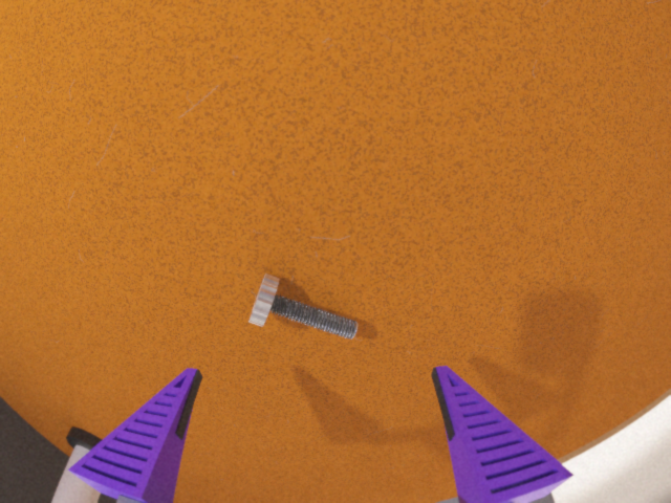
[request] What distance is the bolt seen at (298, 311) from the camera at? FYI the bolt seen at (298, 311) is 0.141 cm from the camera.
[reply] About 0.141 meters, going by the photo. Is 0.141 cm a typo?
